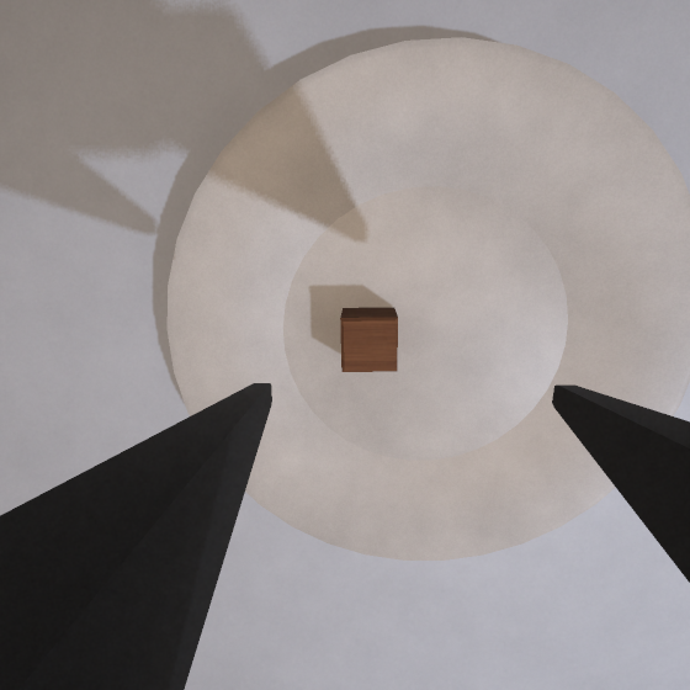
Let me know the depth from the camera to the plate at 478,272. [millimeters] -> I'd say 199 millimetres.
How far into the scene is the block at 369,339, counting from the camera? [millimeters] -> Around 184 millimetres.
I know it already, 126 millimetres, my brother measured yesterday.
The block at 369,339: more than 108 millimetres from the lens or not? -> yes
